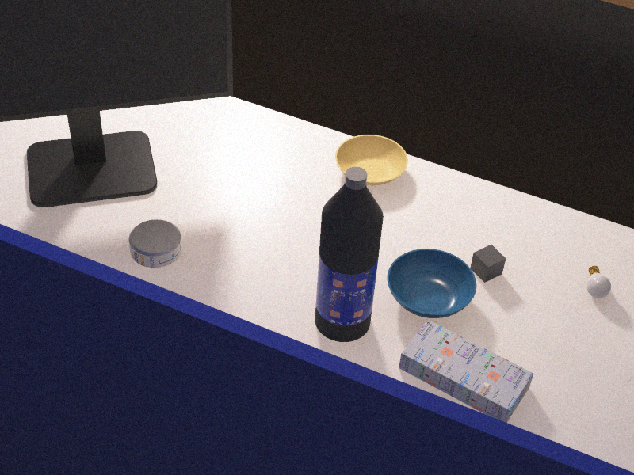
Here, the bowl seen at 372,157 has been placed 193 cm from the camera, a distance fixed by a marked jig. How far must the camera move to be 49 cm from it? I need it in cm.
144 cm
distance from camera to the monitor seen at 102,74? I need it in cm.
approximately 174 cm
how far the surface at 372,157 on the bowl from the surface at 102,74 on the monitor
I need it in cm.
approximately 51 cm
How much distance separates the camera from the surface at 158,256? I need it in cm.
approximately 170 cm
